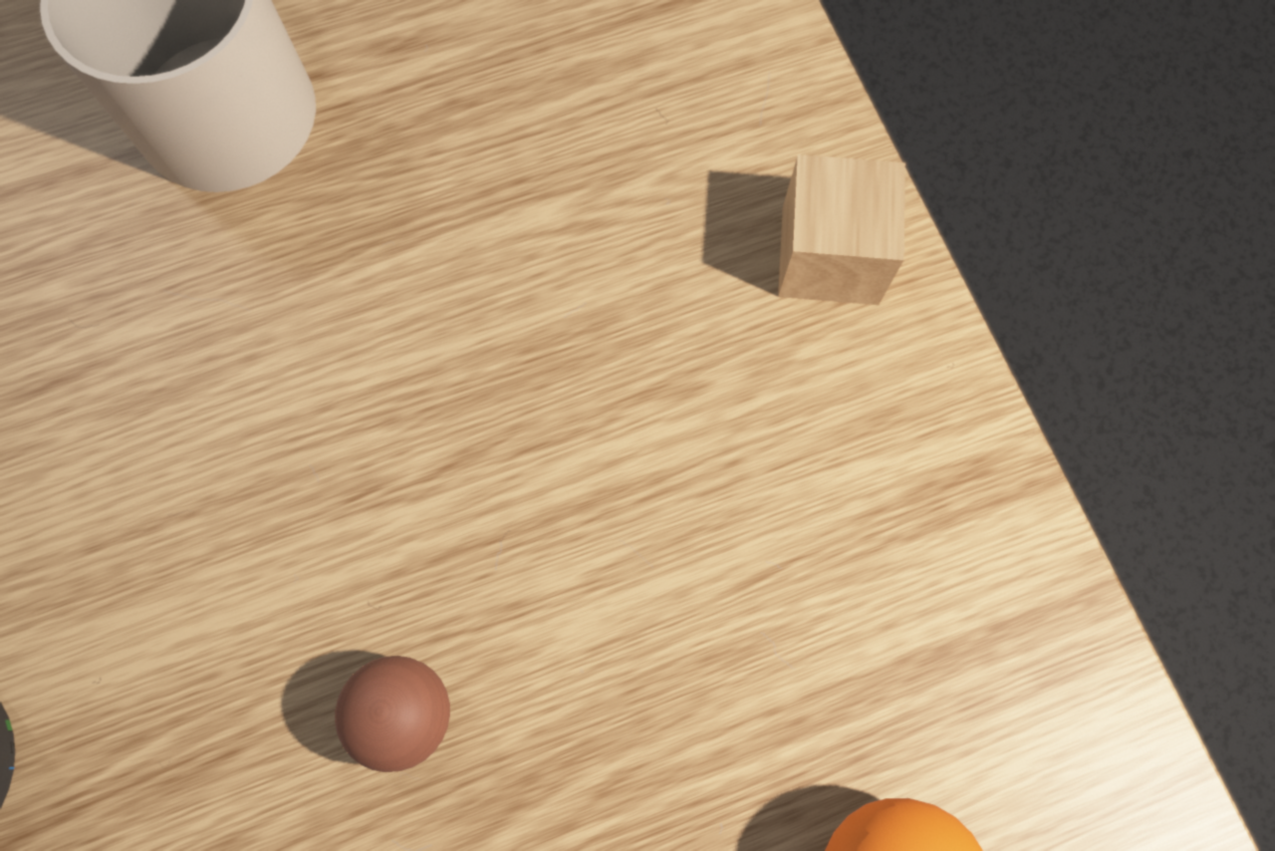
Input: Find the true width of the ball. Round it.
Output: 0.04 m.
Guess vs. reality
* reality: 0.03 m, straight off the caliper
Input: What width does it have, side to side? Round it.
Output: 0.03 m.
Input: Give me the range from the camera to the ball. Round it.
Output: 0.27 m.
